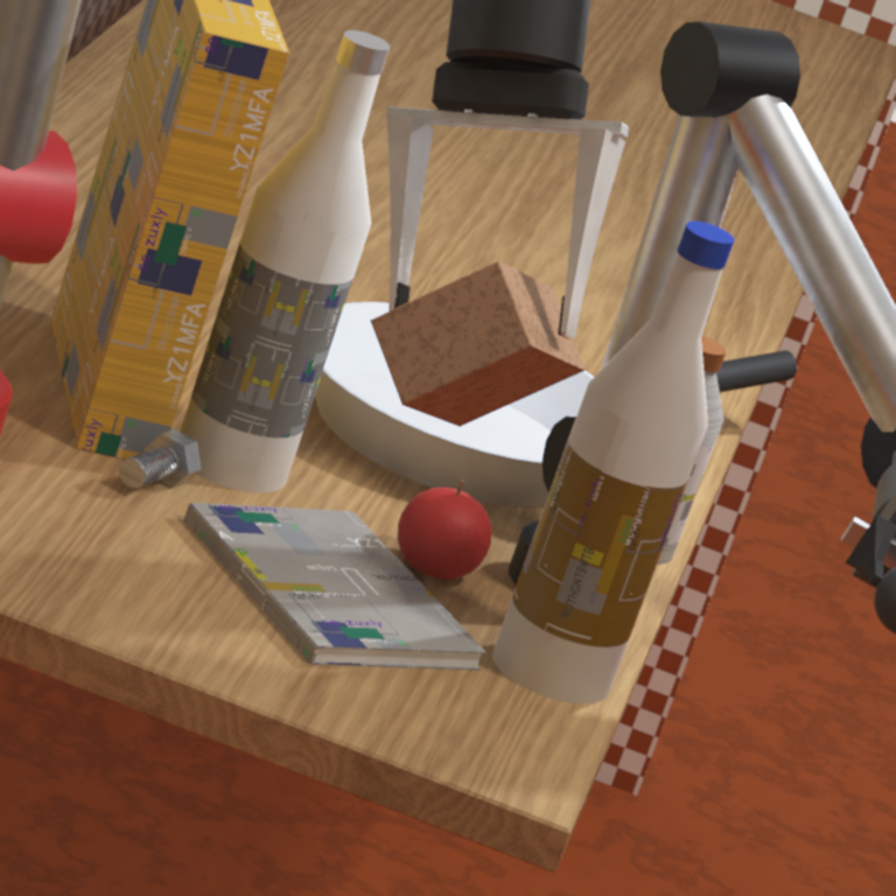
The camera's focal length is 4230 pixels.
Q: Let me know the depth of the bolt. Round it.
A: roughly 9 ft
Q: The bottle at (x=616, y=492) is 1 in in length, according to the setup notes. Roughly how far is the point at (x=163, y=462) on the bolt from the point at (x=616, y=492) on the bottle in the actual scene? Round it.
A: roughly 1 ft
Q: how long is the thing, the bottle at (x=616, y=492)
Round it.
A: That 1 in doesn't fit this picture. I'd estimate 1 ft.
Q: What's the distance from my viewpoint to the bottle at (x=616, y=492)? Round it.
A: roughly 8 ft
